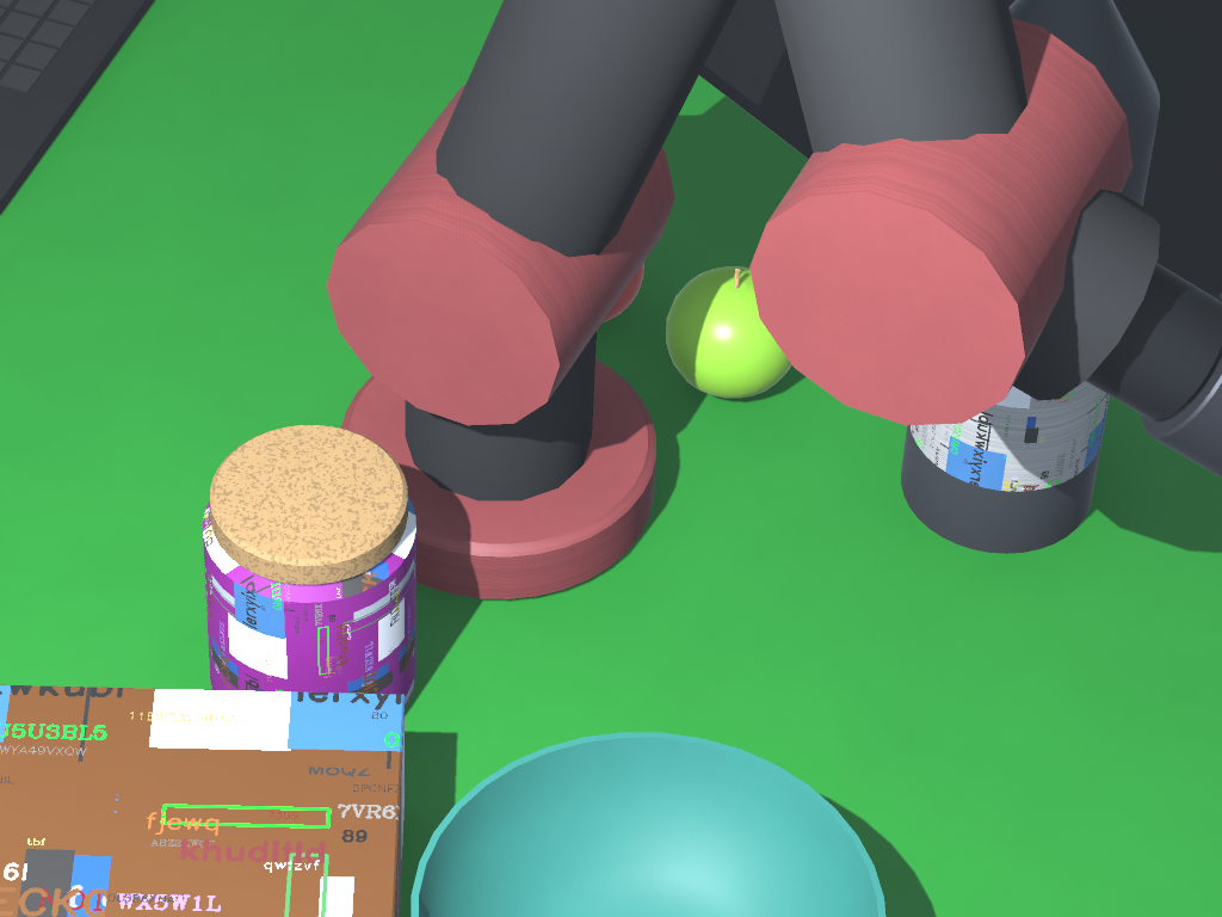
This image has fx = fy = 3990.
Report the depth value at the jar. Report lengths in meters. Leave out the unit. 1.62
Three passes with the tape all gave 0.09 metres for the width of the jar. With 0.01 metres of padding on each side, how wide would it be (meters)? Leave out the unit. 0.11
